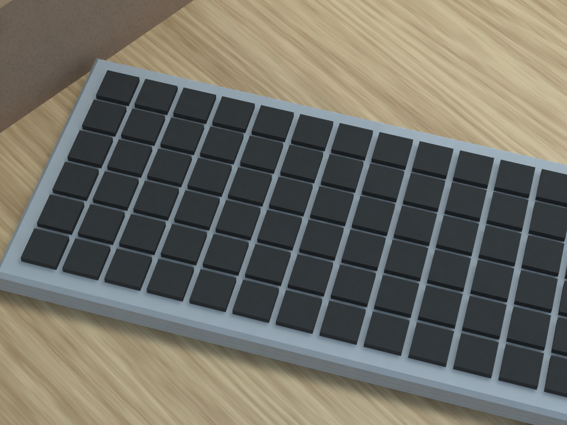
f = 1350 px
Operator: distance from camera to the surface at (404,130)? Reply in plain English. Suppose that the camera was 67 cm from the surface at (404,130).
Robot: The camera is 67 cm from the surface at (404,130).
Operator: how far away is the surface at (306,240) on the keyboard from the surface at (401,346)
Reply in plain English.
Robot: I get 6.9 cm.
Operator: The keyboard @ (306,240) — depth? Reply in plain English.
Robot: That's 62.7 cm.
